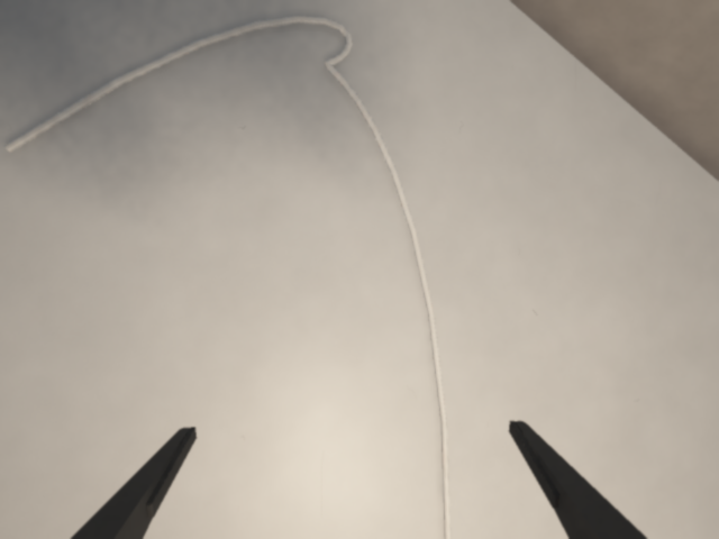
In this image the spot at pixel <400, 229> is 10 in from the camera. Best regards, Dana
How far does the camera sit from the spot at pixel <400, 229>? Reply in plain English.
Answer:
I'll go with the given 10 in.
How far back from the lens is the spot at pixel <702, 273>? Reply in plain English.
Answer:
The camera is 11.9 in from the spot at pixel <702, 273>.
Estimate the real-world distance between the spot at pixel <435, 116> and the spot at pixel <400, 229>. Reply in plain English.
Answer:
I get 2.8 in.
